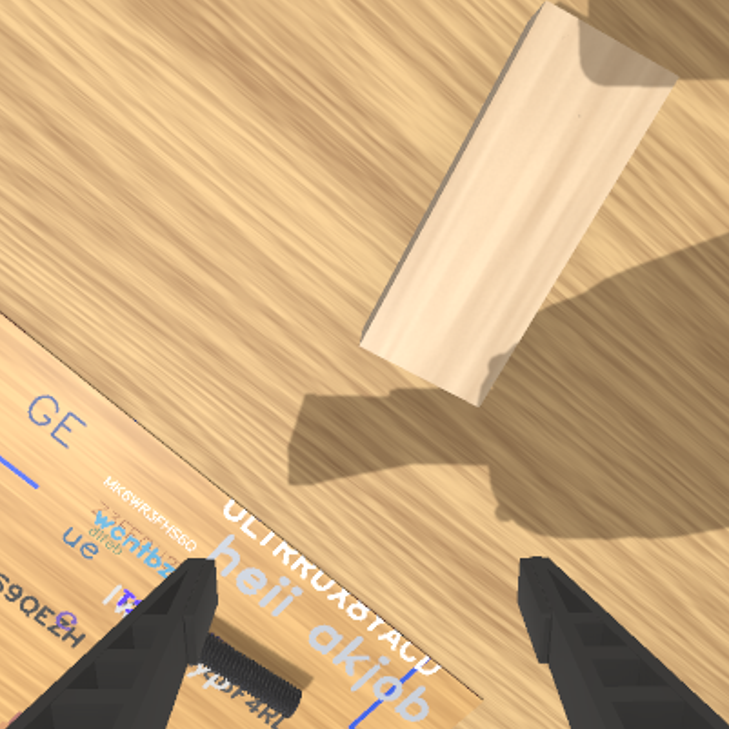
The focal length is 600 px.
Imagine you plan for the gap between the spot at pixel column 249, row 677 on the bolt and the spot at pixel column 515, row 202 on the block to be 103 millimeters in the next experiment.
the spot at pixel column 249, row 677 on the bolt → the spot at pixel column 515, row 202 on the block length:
145 millimeters
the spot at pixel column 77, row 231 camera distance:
149 millimeters
